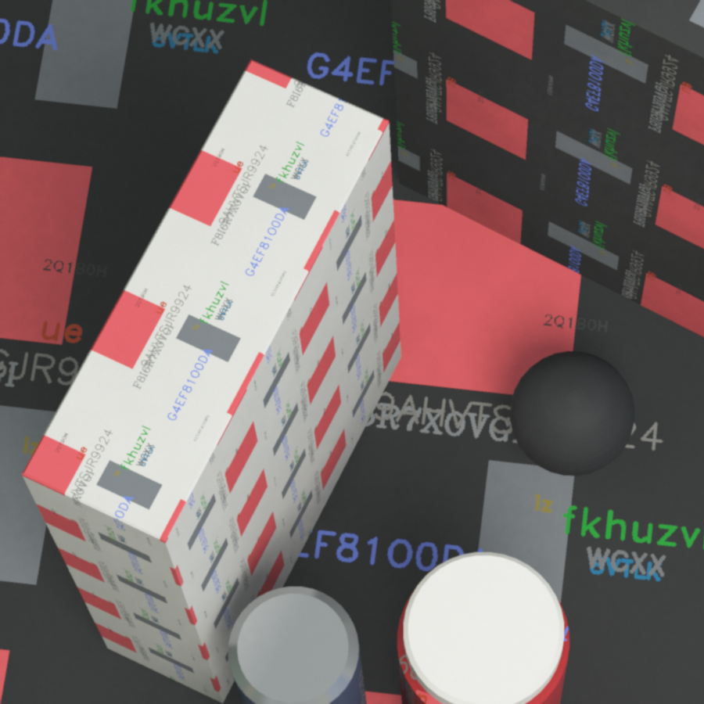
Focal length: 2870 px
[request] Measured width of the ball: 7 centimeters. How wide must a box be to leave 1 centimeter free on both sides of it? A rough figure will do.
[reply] Going by the figure you gave, it's 9 centimeters.
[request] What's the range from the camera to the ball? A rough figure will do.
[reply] Measured from the camera, the ball is 162 centimeters away.
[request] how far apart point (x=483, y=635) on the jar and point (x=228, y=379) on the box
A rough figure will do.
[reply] The straight-line distance between point (x=483, y=635) on the jar and point (x=228, y=379) on the box is 22 centimeters.
